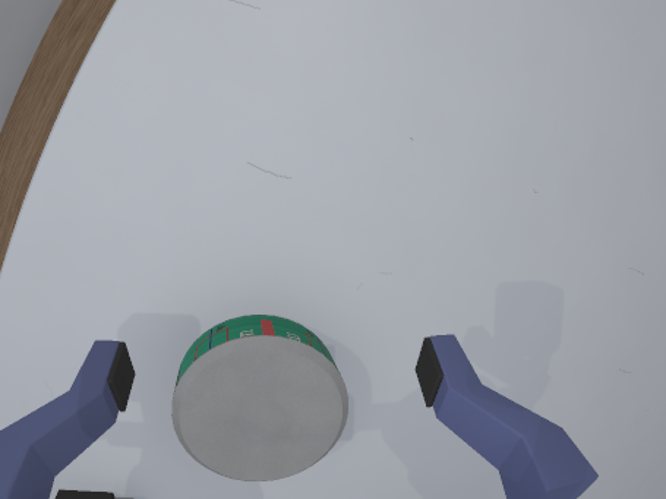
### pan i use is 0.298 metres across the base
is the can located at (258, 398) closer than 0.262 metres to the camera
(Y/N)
Y.

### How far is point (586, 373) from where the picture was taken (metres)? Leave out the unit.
0.285

